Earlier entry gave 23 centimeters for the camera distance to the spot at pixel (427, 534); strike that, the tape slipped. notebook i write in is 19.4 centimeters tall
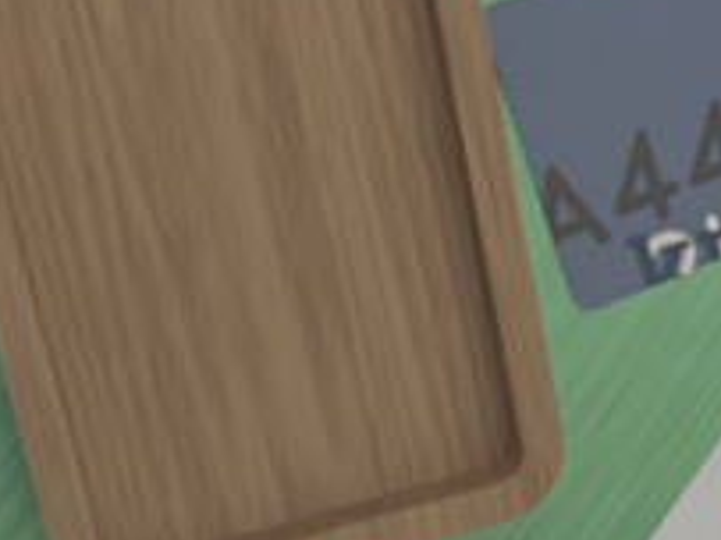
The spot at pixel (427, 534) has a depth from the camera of 23.7 centimeters.
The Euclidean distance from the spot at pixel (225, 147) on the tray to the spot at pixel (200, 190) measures 0.8 centimeters.
